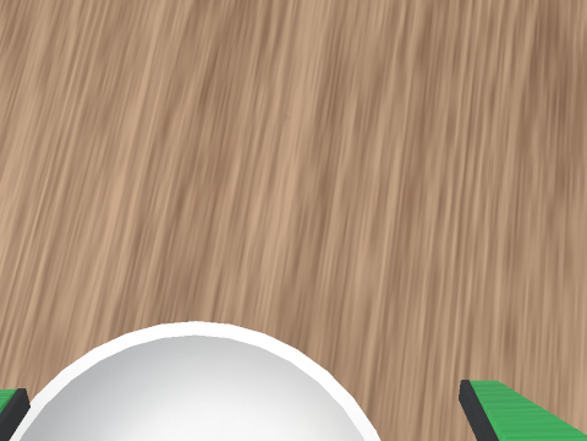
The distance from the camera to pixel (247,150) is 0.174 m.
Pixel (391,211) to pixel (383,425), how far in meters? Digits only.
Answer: 0.065
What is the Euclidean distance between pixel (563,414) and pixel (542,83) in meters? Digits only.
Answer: 0.106
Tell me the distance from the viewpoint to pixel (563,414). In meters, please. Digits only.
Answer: 0.154
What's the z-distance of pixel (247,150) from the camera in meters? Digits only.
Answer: 0.174
